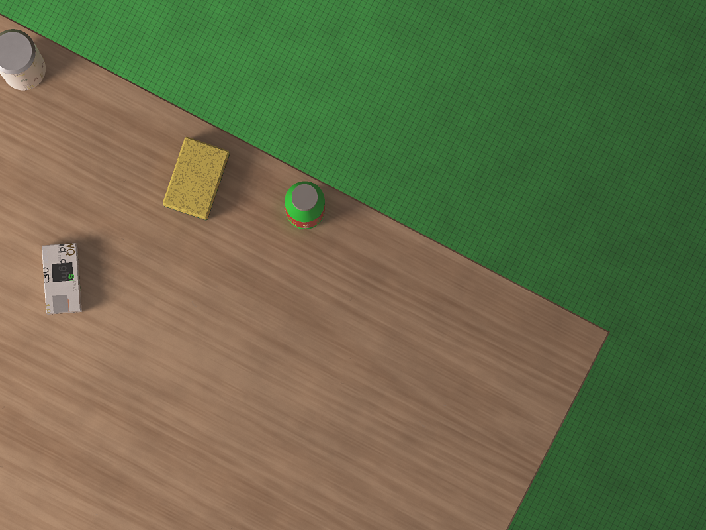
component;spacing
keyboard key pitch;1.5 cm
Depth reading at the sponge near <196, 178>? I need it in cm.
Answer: 352
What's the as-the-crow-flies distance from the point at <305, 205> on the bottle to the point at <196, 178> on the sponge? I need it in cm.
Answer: 18
